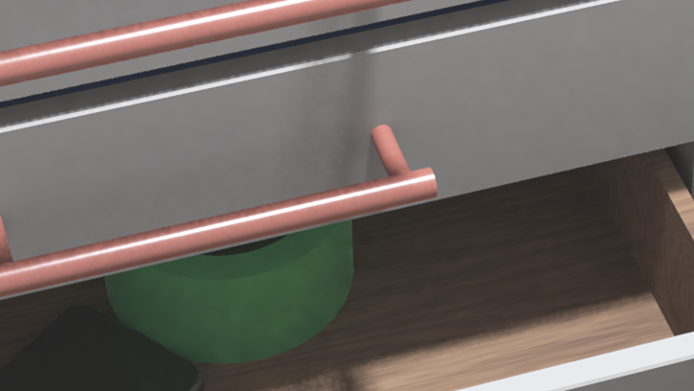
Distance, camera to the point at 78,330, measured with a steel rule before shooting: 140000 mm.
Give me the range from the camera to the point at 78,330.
140000 mm can't be right. It looks like about 1041 mm.

